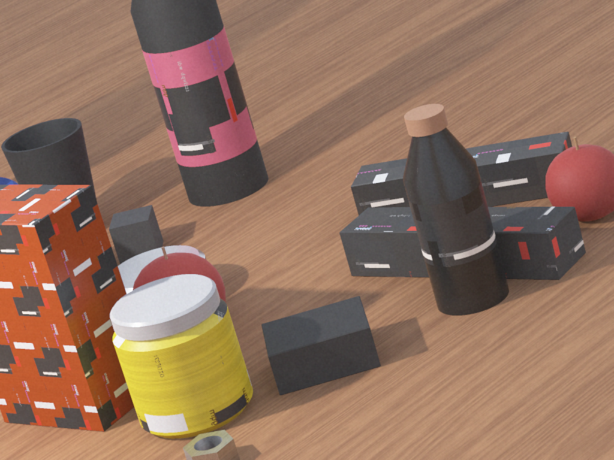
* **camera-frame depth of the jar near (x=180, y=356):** 1.6 m
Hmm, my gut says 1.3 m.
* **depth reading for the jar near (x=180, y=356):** 1.6 m
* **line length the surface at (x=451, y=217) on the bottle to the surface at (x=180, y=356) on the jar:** 0.23 m
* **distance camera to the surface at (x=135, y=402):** 1.63 m
